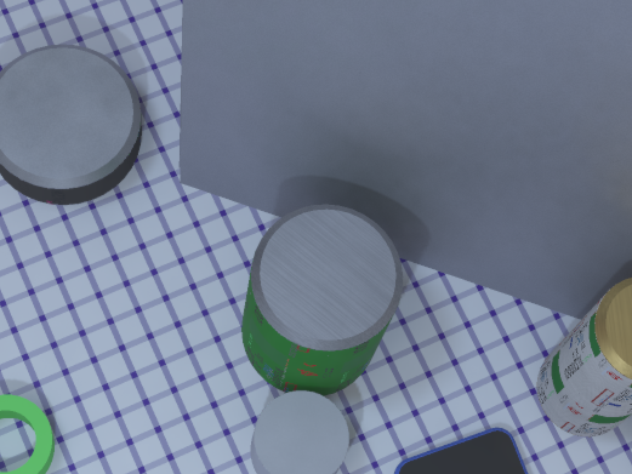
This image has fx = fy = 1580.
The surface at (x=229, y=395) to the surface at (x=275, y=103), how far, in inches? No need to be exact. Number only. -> 7
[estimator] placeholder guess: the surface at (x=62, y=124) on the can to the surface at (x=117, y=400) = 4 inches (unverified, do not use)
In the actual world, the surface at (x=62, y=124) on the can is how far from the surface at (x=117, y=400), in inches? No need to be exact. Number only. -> 6
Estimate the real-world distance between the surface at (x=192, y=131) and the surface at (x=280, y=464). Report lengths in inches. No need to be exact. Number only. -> 7
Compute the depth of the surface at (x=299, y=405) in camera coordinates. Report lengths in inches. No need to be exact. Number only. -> 32
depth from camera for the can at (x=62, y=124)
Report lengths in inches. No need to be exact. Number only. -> 34
